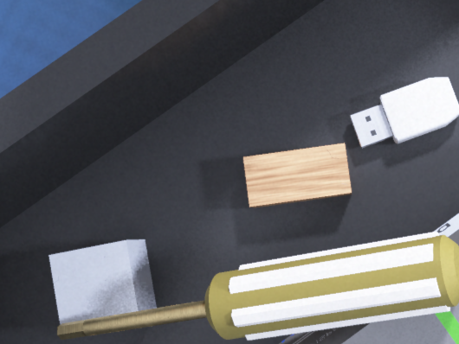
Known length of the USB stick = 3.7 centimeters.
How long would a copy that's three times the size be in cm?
11.1 centimeters
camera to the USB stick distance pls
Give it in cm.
~30.9 centimeters
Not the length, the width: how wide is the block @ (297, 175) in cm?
~1.7 centimeters
